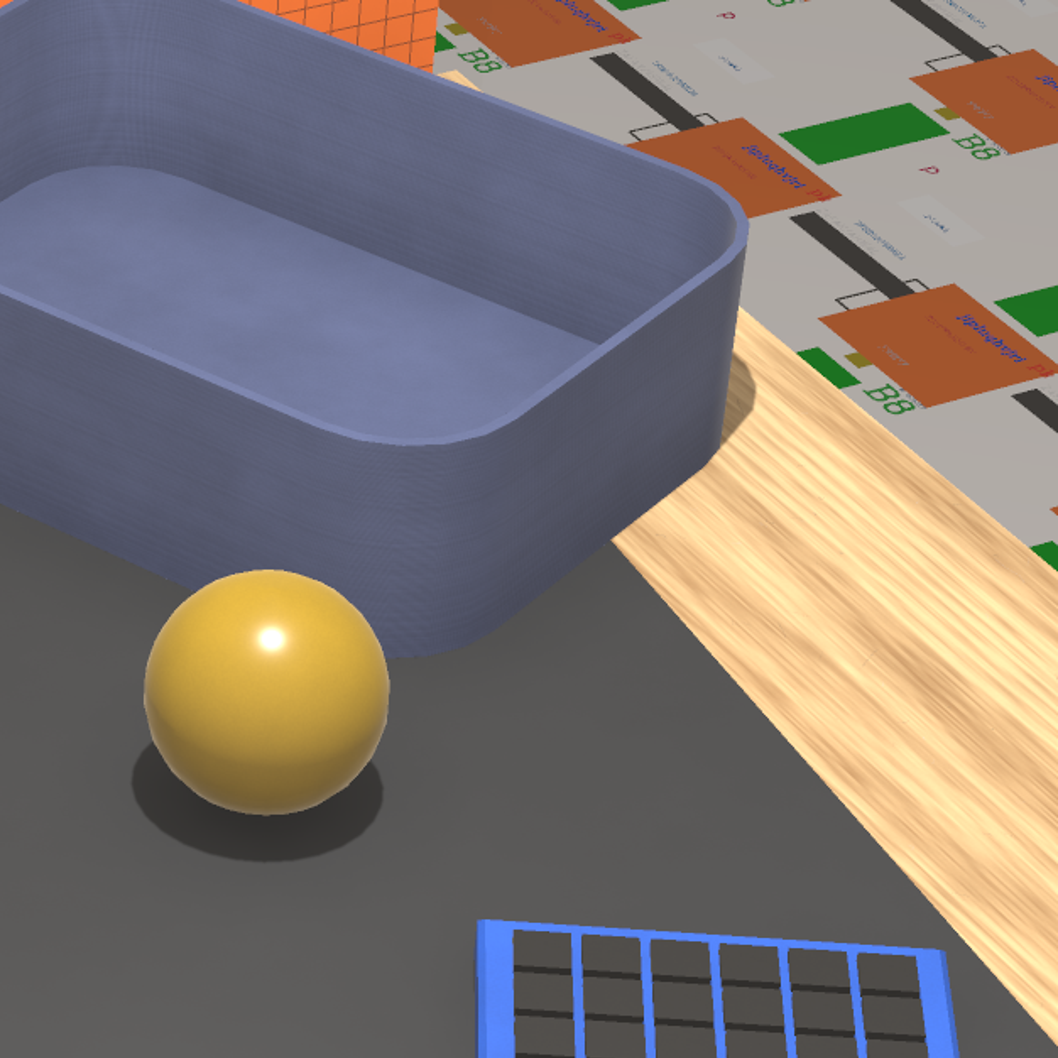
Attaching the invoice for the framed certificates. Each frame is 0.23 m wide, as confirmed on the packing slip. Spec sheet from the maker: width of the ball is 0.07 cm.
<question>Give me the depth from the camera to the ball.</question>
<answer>Looks like 1.38 m.</answer>
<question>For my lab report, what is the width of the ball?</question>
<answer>I think there's been a mix-up: it looks like 0.07 m, not 0.07 cm.</answer>
